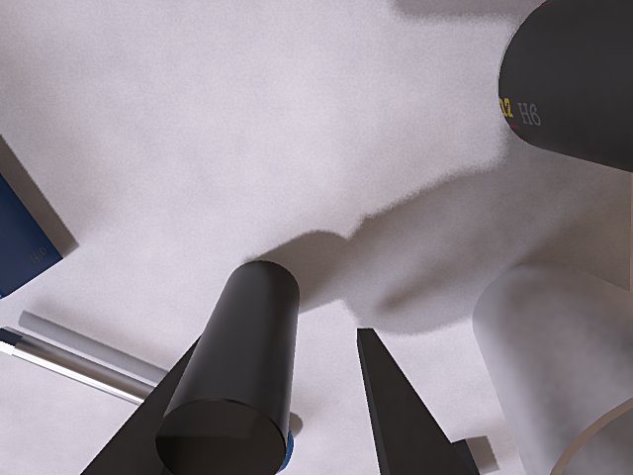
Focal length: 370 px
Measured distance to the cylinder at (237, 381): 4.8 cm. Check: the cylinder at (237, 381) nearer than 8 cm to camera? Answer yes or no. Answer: yes
